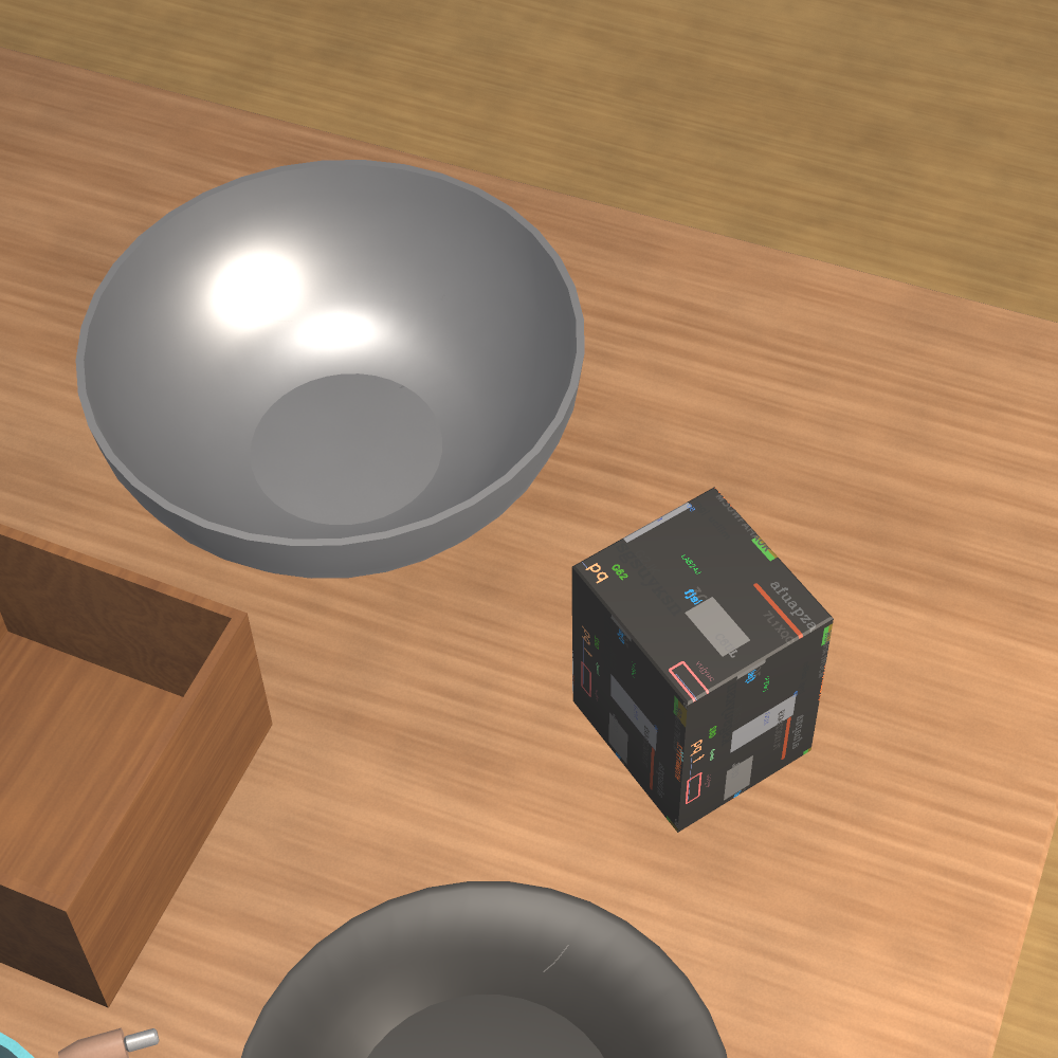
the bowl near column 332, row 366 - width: 18.8 cm
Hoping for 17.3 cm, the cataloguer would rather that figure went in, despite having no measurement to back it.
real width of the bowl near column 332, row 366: 18.8 cm
